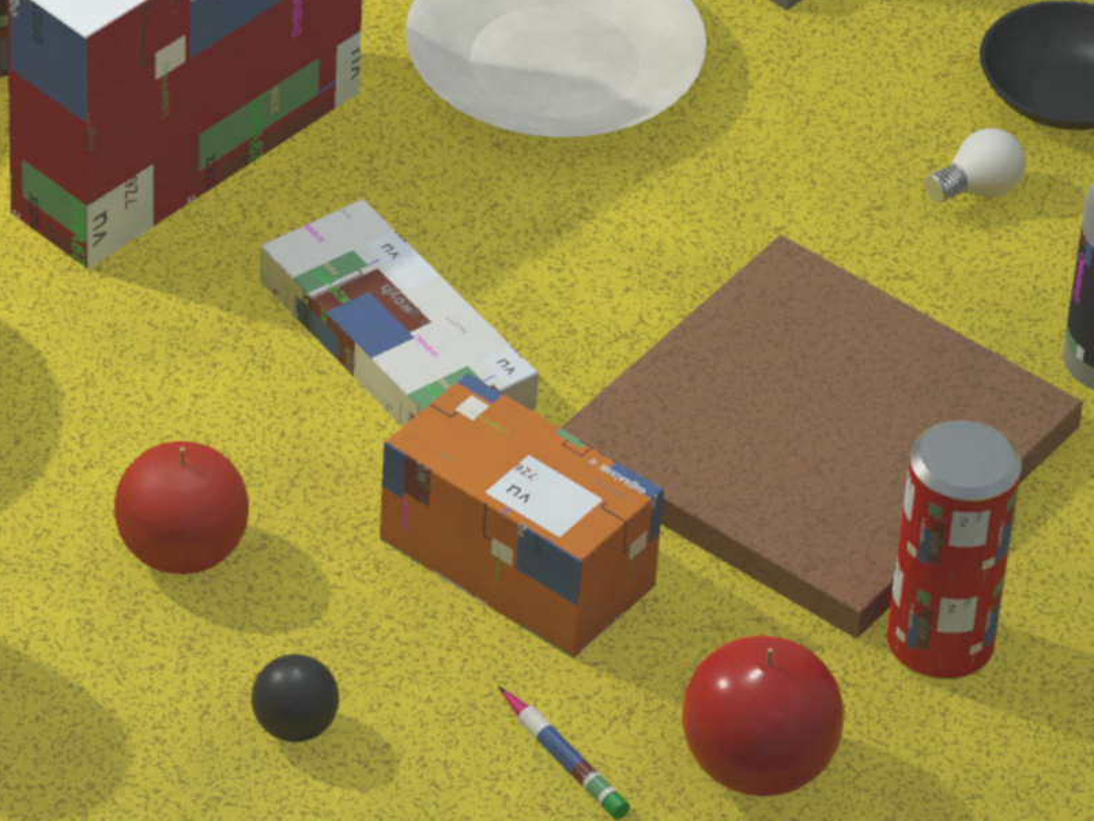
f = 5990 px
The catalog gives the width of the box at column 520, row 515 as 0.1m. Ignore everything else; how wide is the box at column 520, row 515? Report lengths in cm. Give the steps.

True span: about 10.0 cm (your figure)
No estimate is needed, so the answer is 10.0 cm.
